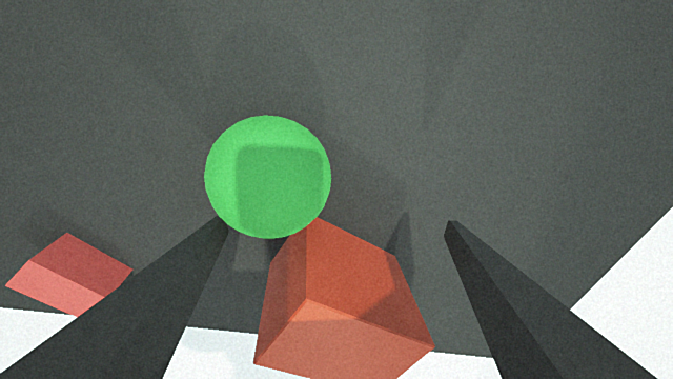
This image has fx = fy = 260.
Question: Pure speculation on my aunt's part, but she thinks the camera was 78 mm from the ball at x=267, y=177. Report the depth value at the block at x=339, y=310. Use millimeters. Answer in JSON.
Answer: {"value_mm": 111}

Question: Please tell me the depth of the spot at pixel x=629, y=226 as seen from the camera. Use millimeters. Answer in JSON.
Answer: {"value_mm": 203}

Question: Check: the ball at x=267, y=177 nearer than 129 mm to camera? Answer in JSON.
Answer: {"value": true}

